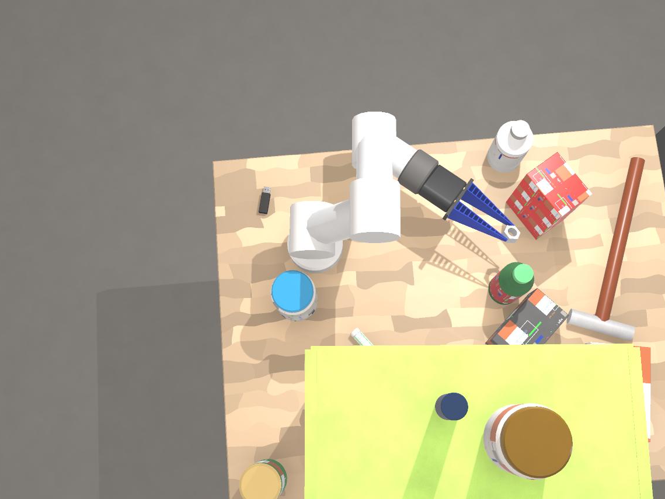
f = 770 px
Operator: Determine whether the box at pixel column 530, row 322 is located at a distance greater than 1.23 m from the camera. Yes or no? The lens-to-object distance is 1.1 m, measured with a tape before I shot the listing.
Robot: No.
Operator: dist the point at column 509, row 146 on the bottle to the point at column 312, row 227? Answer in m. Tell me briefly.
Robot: Straight line: 0.32 m.
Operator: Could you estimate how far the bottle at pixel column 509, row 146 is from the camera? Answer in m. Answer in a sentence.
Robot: The camera is 1.12 m from the bottle at pixel column 509, row 146.
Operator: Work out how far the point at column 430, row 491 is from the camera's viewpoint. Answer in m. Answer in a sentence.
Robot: The depth is 0.67 m.
